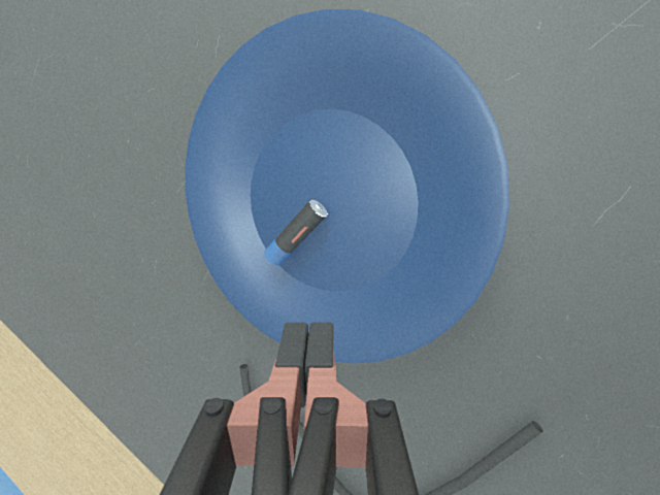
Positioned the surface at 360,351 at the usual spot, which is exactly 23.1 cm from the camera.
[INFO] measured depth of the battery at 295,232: 22.7 cm
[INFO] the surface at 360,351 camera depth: 23.1 cm
